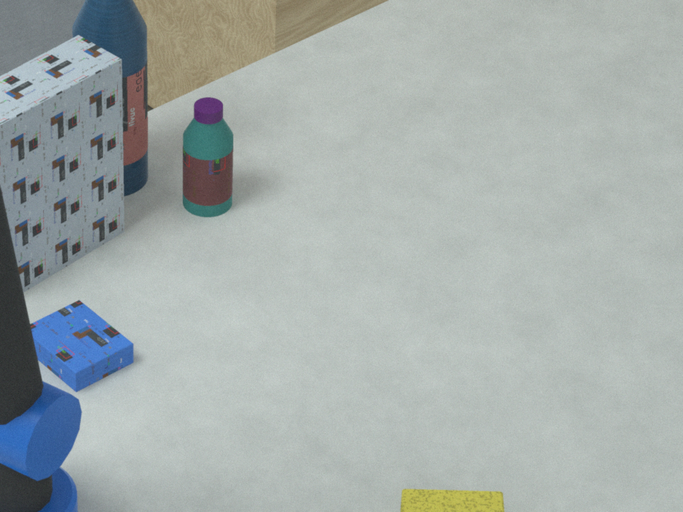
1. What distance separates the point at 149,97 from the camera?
3.84 m
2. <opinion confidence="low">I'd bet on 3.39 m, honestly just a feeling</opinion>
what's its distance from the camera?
3.84 m
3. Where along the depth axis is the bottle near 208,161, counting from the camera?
2.52 m
